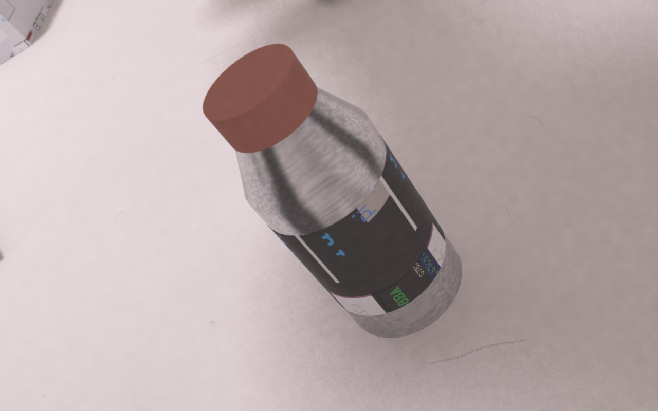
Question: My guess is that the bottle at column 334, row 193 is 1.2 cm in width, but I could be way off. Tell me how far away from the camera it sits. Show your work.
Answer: Real span: about 4.3 cm
Opposite edges: (274, 232), (391, 153)
Span in pixels = sqrt((391 - 274)^2 + (232 - 153)^2) = 141 px
Focal length: about 690 px
Distance = focal length * real span / span in pixels = 690 * 4.3 / 141 = 21.0 cm
